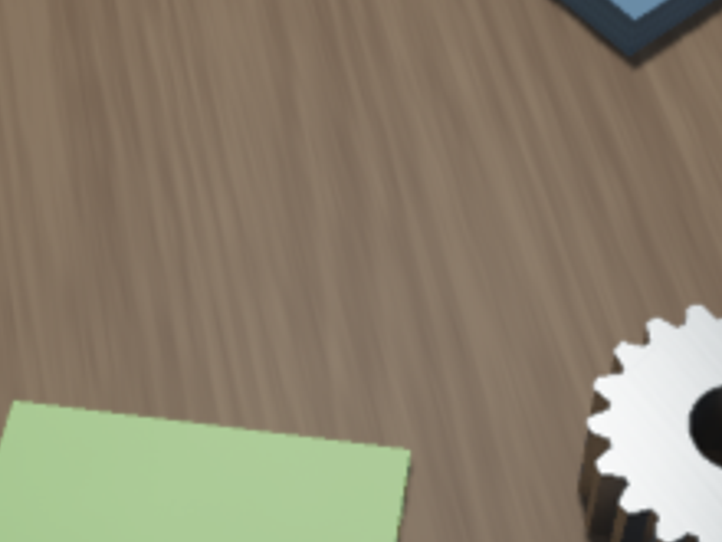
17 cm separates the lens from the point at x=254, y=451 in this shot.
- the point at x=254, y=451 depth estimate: 17 cm
